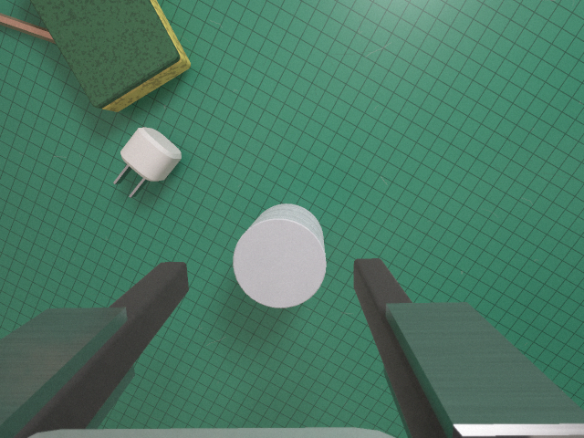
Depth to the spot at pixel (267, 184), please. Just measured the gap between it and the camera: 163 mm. 163 mm
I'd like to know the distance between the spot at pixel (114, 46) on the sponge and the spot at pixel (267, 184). 84 mm
